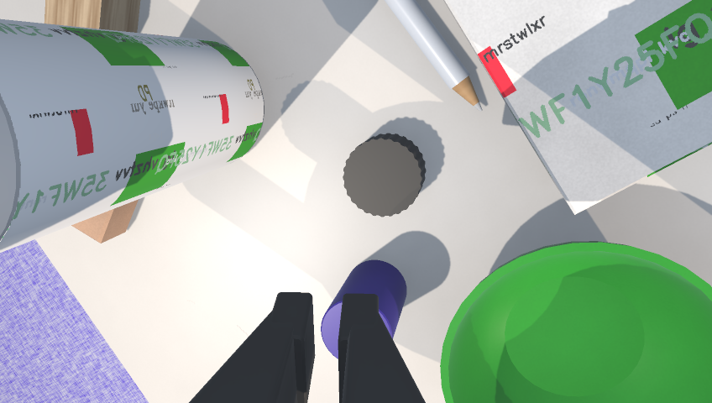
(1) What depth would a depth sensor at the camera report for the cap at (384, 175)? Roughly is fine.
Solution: 0.2 m
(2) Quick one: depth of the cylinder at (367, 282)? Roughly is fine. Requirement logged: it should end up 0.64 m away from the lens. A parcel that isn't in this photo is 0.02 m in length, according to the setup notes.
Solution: 0.21 m
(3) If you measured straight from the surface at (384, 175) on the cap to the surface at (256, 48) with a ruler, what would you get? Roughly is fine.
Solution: 0.08 m
